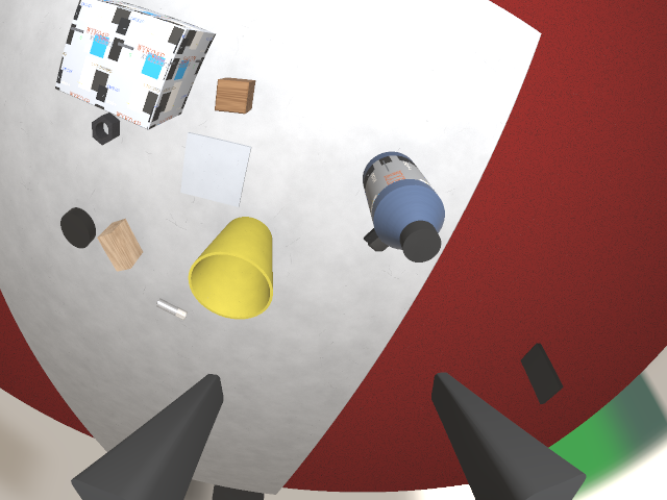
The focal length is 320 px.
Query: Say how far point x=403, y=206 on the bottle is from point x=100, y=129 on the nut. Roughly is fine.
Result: 14 inches
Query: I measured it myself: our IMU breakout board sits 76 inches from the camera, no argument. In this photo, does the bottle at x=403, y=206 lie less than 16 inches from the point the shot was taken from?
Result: yes
